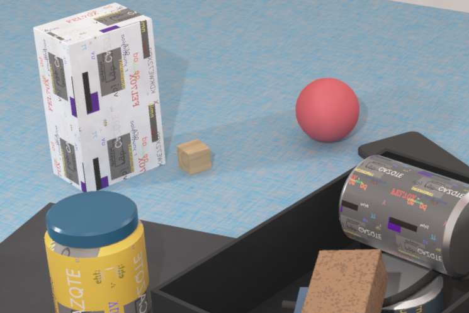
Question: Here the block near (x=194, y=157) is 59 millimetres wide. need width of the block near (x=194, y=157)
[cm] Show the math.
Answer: Real size = 5.9 cm (from the question)
No estimate is needed, so the answer is 5.9 cm.
